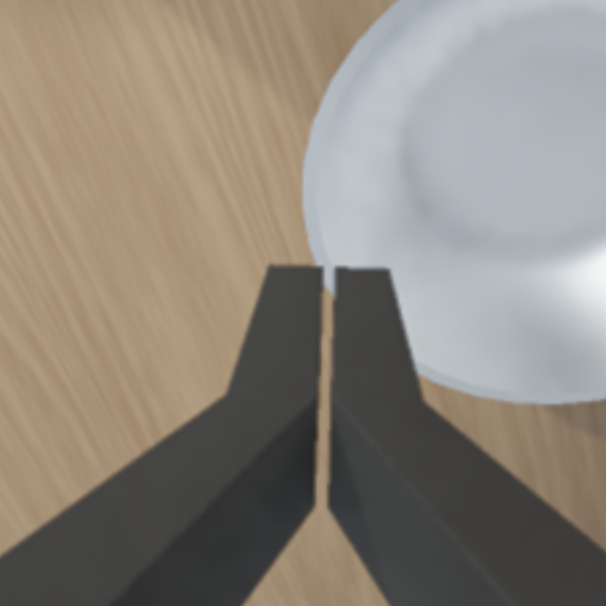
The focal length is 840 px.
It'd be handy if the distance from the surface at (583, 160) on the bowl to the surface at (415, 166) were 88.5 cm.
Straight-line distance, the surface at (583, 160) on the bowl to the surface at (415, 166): 4.1 cm.
